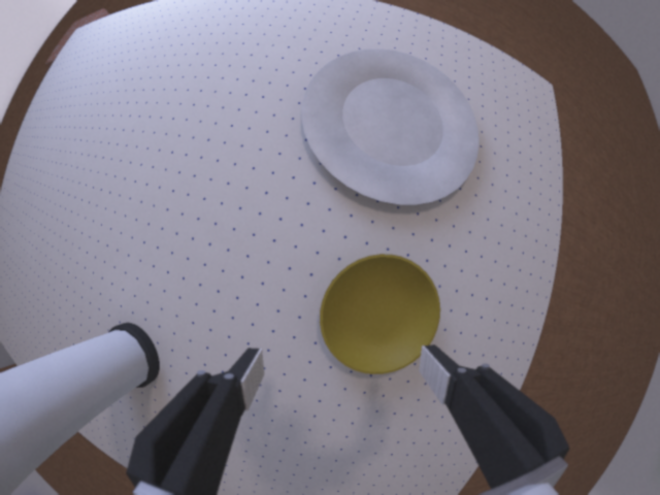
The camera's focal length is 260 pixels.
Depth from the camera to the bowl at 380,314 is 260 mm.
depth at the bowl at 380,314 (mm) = 260
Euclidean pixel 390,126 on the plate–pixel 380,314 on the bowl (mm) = 210
